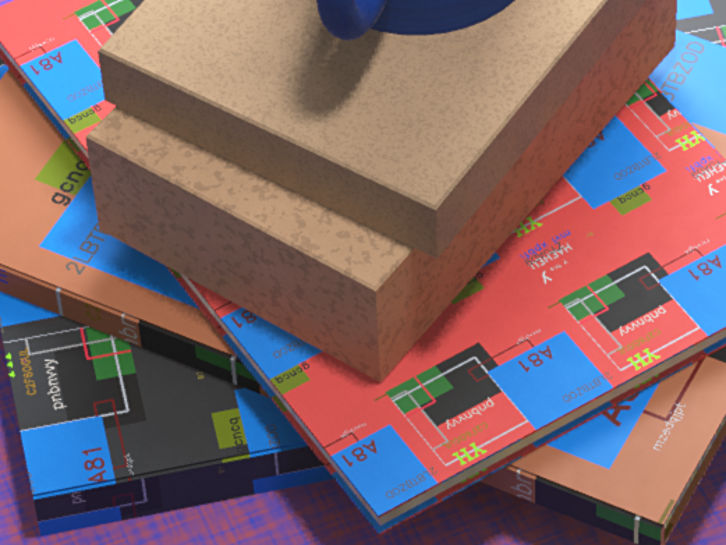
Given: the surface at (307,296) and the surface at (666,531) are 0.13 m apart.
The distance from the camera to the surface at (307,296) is 1.06 m.
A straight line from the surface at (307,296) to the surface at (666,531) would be 0.13 m long.
